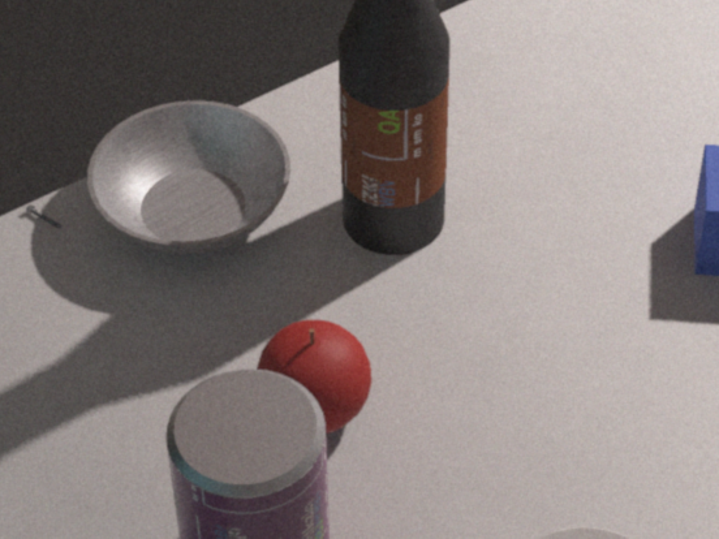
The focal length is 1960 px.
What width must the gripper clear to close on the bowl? 11.5 cm
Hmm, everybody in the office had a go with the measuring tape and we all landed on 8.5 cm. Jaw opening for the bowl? 8.5 cm
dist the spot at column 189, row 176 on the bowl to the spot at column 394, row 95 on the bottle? 13.5 cm
